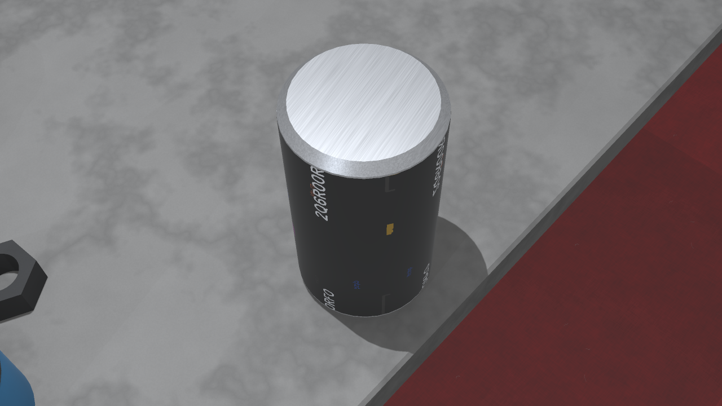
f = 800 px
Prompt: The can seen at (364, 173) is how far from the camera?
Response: approximately 28.3 cm

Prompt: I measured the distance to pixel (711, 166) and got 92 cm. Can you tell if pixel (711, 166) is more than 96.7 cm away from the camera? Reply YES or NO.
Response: NO

